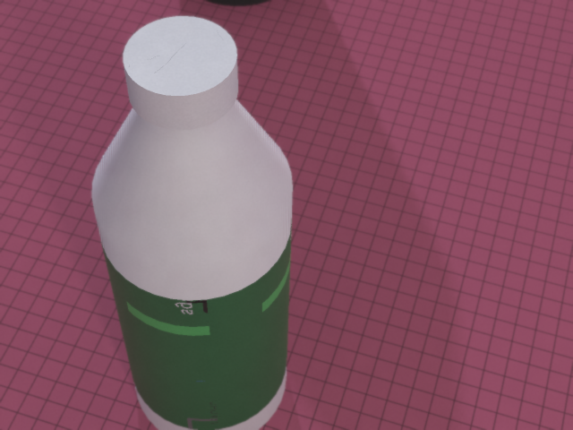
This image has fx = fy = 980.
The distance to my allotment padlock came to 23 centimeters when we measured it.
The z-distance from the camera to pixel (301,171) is 47 centimeters.
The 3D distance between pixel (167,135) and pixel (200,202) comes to 2 centimeters.
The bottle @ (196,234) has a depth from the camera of 28 centimeters.
